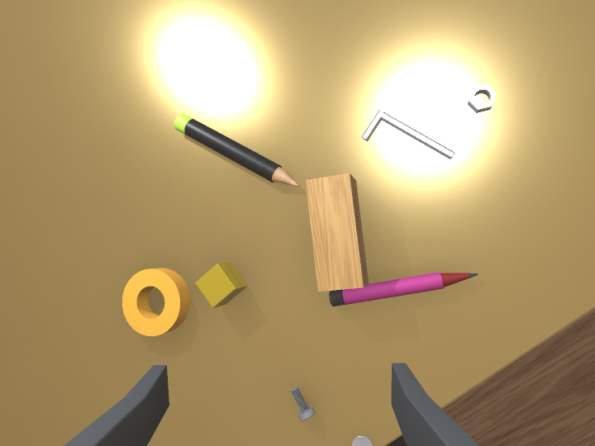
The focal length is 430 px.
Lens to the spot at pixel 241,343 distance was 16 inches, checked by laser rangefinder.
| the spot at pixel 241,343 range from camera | 16 inches |
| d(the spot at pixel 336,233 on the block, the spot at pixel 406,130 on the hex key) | 4.3 inches |
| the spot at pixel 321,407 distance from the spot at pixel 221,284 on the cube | 5.6 inches |
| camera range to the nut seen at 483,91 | 13.9 inches |
